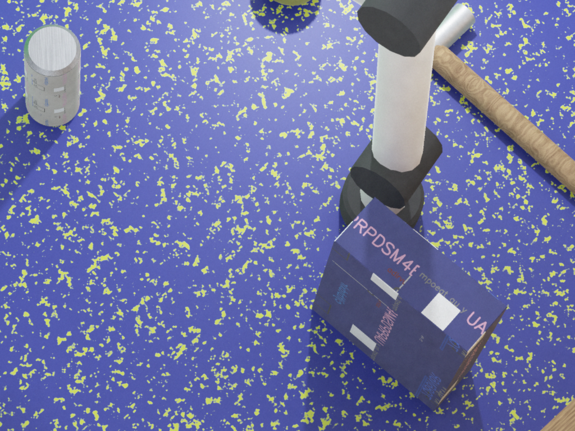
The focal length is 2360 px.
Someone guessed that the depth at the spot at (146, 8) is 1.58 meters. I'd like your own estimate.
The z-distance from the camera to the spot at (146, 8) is 2.37 meters.
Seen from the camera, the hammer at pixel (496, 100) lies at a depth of 2.35 meters.
